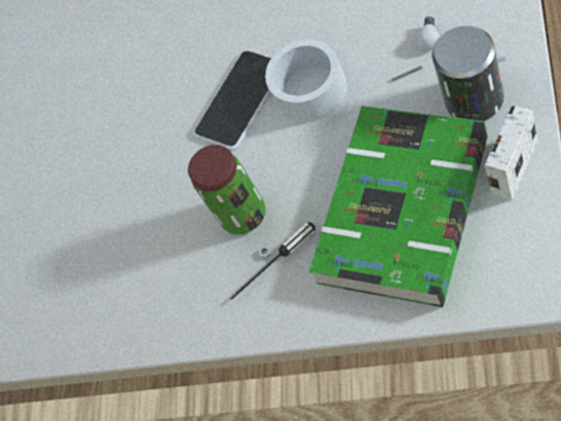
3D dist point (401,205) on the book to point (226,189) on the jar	20 cm
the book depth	134 cm
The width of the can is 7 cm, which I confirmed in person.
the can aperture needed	7 cm
